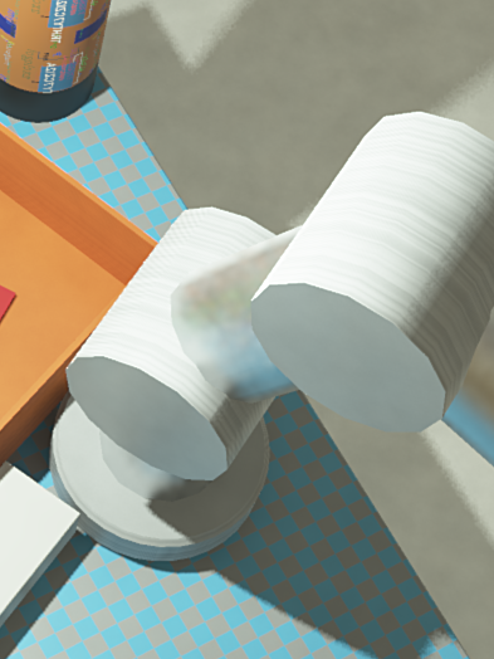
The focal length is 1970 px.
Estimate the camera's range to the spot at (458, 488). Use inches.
79.9 in
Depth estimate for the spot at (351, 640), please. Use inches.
50.9 in
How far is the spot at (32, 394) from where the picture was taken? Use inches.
49.1 in
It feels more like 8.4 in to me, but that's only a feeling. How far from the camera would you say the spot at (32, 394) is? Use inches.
49.1 in
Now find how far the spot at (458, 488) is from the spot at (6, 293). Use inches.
31.6 in
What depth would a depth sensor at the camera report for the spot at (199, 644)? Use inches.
50.1 in
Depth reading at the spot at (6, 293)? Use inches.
53.2 in
